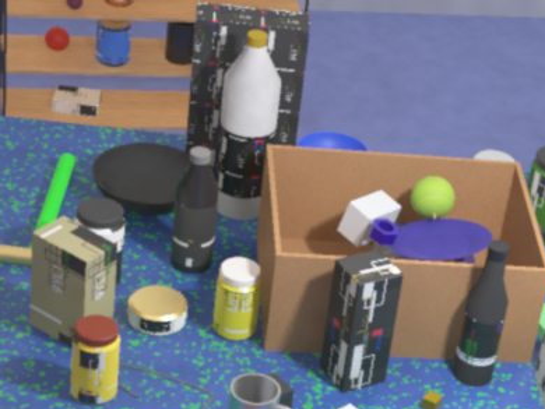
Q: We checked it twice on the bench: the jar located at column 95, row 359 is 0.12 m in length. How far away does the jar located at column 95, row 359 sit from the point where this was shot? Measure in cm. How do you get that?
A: Actual size = 12.0 cm (given)
Edge pixels: (92, 404), (97, 314)
Size in pixels = sqrt((97 - 92)**2 + (404 - 314)**2) = 90 px
Focal length ~ 1800 px
Distance from the camera = focal length * actual size / size in pixels = 1800 * 12.0 / 90 = 240.0 cm
